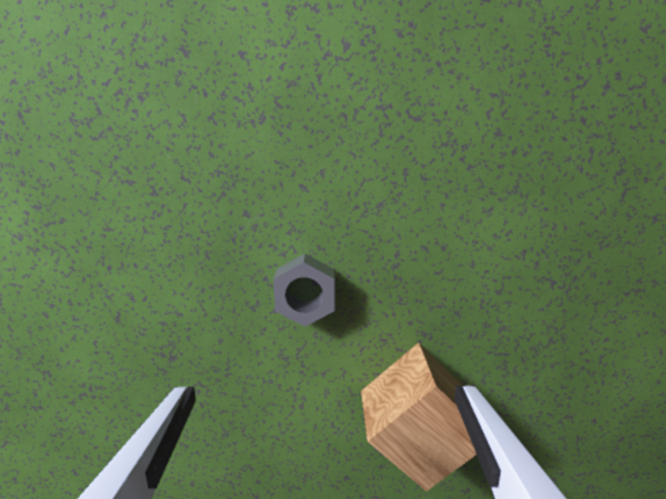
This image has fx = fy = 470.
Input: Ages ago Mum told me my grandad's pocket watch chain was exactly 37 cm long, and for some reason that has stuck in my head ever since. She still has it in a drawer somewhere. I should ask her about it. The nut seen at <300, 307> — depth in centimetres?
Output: 20.6 cm
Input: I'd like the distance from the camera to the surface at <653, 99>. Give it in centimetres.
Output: 19.2 cm
